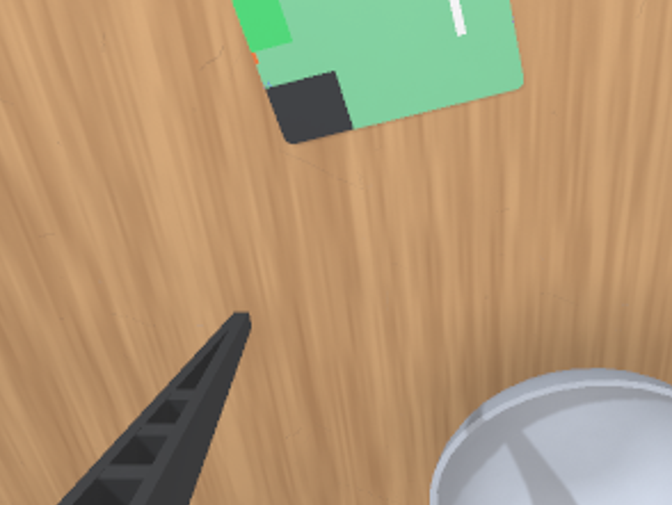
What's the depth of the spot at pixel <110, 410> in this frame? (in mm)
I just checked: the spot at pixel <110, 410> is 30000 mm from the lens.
It looks closer to 284 mm, so I'd double-check that 30000 mm.
